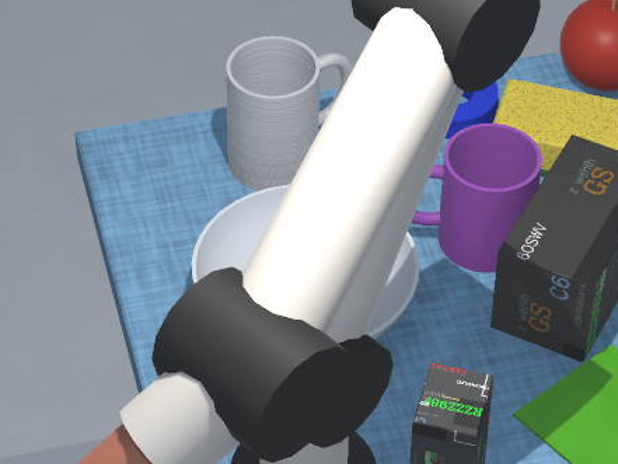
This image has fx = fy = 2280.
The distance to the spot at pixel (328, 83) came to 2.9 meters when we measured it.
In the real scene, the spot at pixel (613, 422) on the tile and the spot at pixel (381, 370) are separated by 0.2 meters, point to point.
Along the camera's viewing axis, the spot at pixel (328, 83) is 2.9 meters out.
